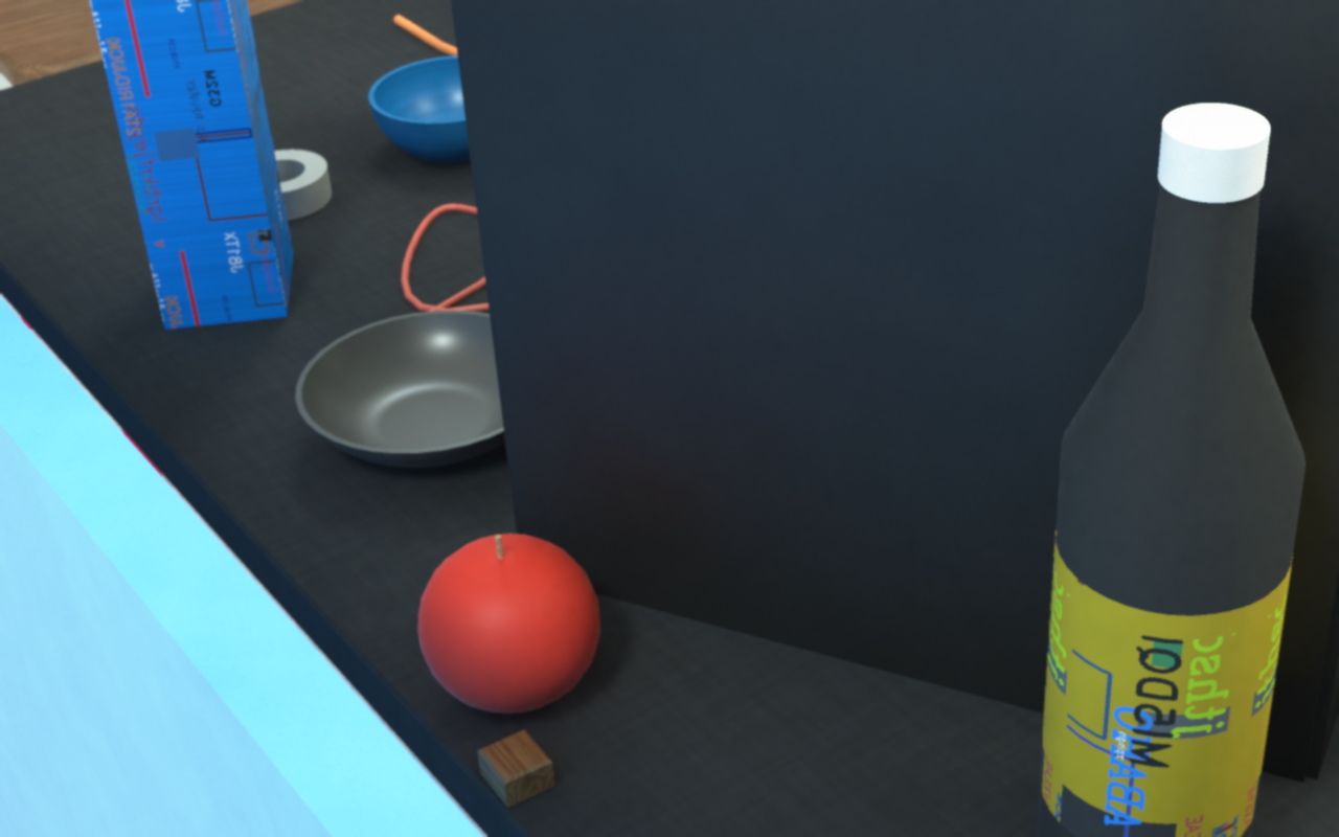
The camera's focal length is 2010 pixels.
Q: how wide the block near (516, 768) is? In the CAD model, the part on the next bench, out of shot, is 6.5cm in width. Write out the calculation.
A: Distance ≈ 78.9 cm
Opposite edges: (488, 781), (545, 754)
Span in pixels = sqrt((545 - 488)^2 + (781 - 754)^2) = 63 px
Actual span = distance * span in pixels / focal length = 78.9 * 63 / 2010 = 2.5 cm
